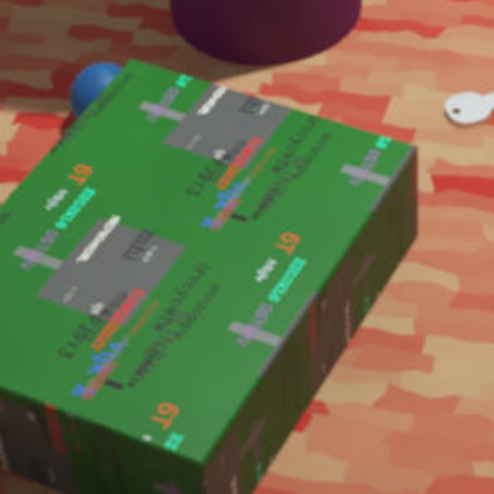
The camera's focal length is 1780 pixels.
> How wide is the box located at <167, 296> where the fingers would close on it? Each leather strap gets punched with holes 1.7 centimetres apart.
The box located at <167, 296> has a width of 13.4 centimetres.
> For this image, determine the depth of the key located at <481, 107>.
The depth of the key located at <481, 107> is 76.1 centimetres.
